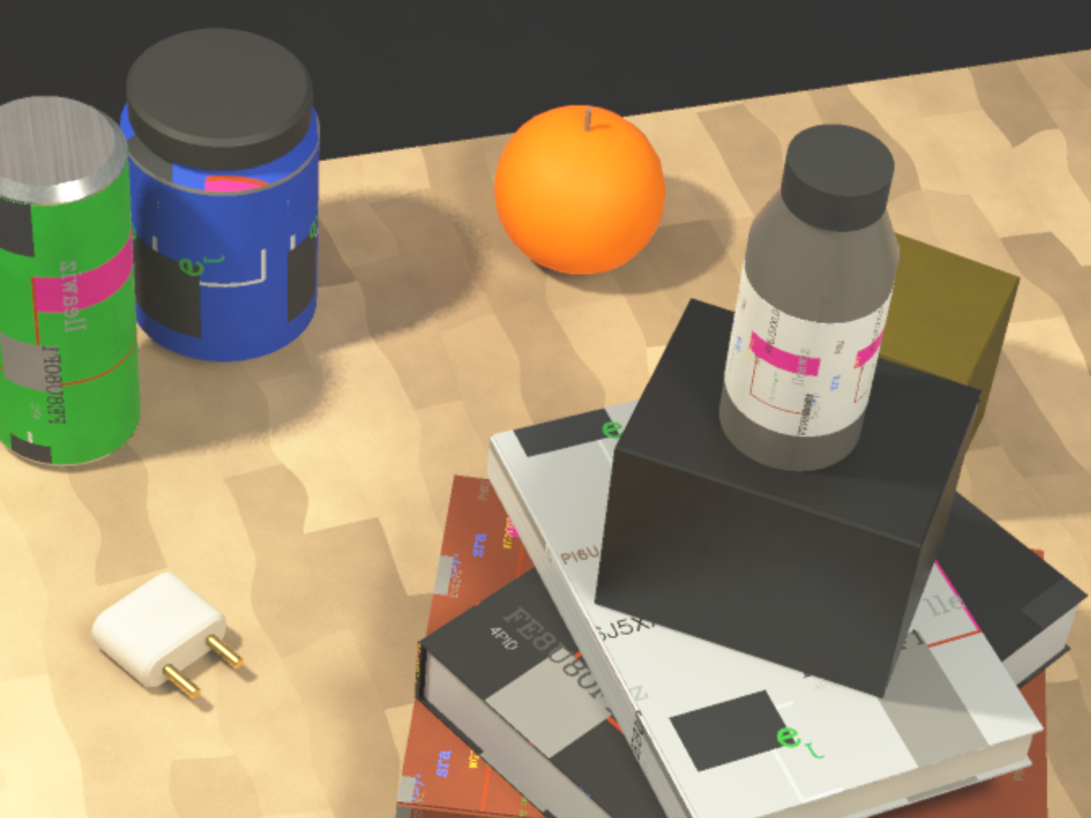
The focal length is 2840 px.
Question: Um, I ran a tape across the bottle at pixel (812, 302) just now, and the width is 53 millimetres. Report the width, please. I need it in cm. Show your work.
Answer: Real size = 5.3 cm (your figure)
So the width is 5.3 cm.
